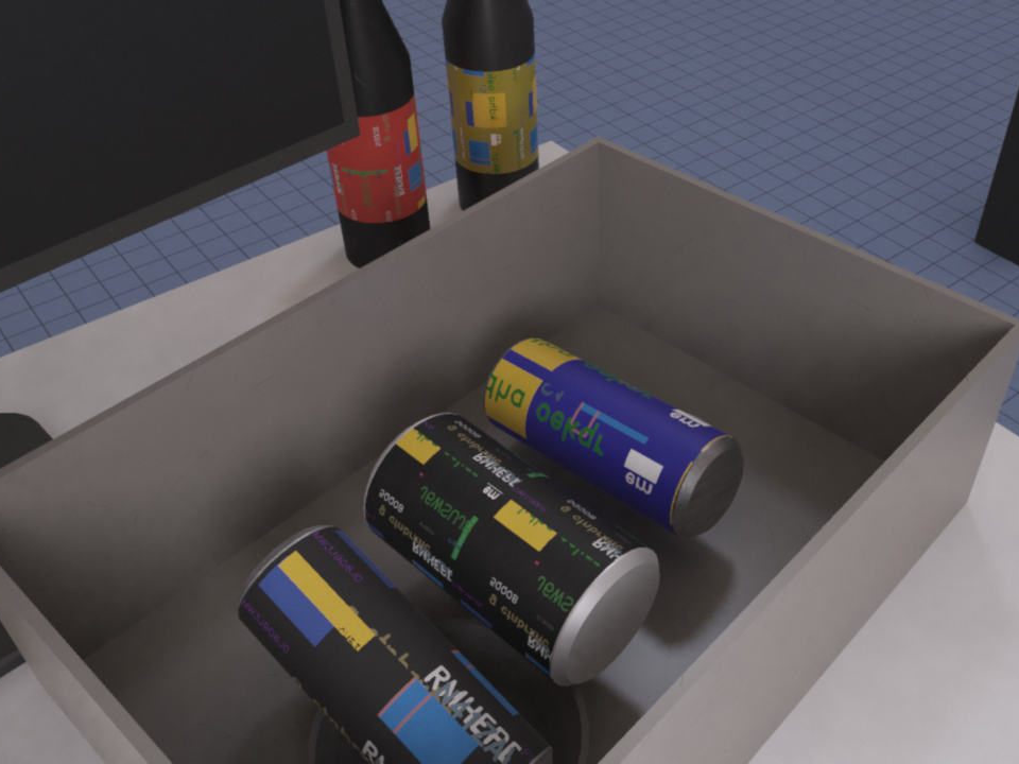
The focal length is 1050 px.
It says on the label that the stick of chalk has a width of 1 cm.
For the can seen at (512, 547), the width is 6 cm.
